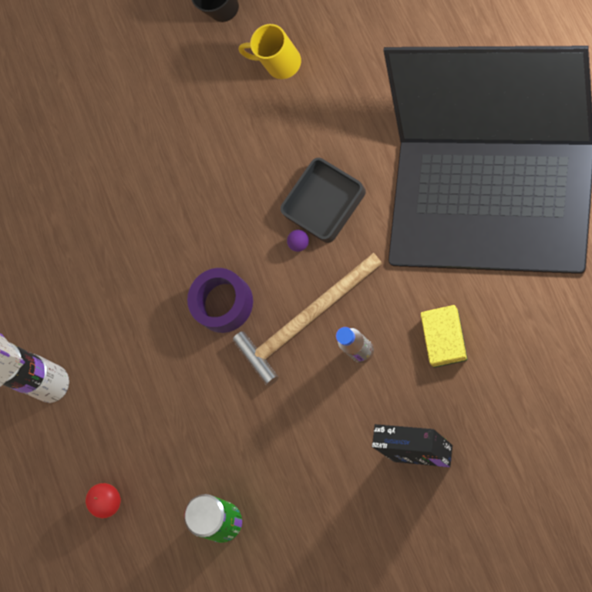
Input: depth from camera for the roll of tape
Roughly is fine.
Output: 291 centimeters
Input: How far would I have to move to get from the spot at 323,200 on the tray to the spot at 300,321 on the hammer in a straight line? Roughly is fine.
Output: 24 centimeters
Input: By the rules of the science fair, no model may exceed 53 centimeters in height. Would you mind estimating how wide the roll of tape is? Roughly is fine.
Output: 12 centimeters
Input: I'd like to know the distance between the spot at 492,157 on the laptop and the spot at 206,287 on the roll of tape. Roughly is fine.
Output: 58 centimeters
